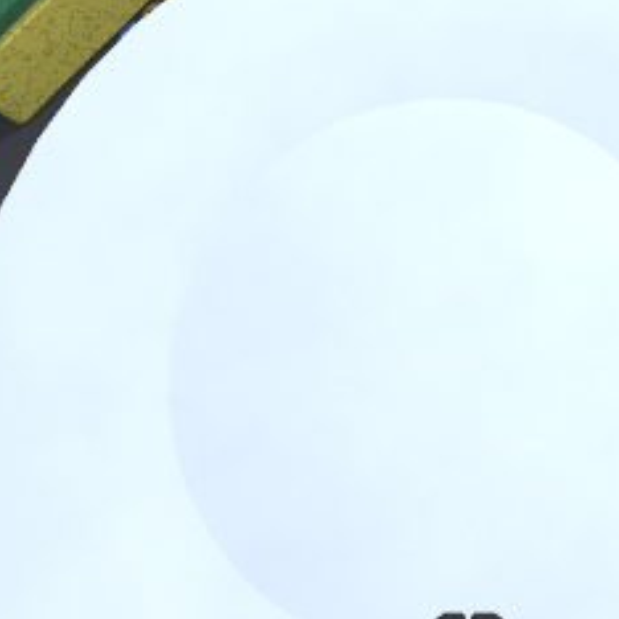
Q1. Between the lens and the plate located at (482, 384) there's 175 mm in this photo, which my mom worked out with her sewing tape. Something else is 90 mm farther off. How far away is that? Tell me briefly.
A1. That would be 265 mm.

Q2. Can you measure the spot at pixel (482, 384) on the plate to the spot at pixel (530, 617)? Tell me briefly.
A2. I get 48 mm.

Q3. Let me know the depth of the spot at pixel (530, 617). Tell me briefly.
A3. That's 161 mm.

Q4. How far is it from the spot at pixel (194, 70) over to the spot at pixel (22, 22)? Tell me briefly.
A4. 50 mm

